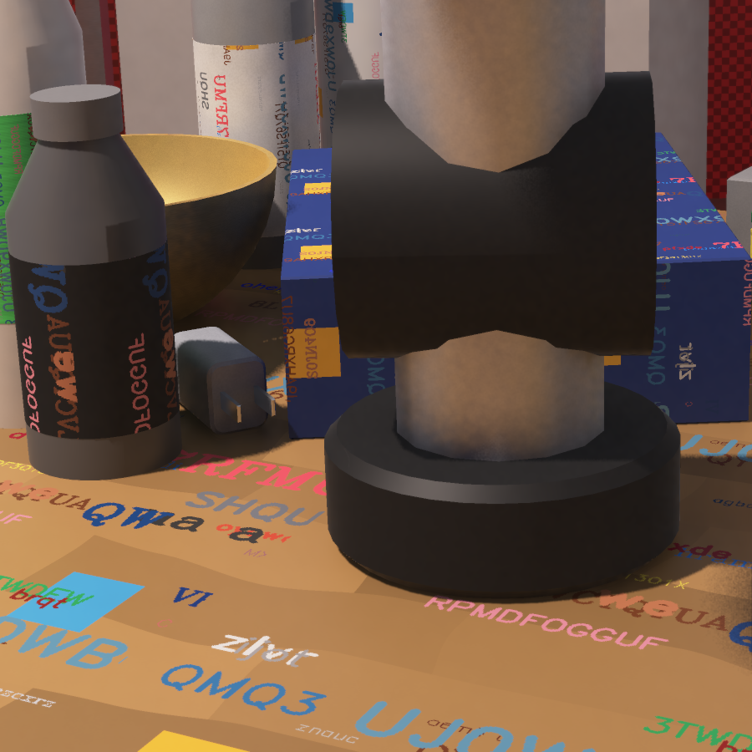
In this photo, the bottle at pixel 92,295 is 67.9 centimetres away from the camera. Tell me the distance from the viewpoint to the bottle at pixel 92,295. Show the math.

Distance = 67.9 cm (your figure)
There's nothing to calculate: the depth is 67.9 cm.
